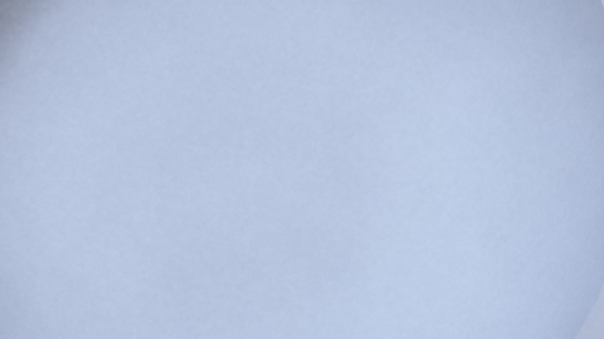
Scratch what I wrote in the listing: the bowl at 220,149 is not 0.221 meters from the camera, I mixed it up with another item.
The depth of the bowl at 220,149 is 0.255 meters.
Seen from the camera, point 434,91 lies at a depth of 0.257 meters.
